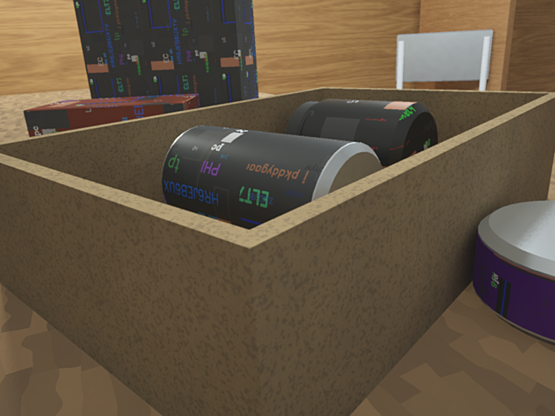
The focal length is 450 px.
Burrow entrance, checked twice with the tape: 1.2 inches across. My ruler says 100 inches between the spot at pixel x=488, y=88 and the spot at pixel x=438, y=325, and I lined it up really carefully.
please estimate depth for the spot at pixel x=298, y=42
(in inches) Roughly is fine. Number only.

125

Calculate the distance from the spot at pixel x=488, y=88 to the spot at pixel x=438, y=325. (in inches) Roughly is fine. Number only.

100

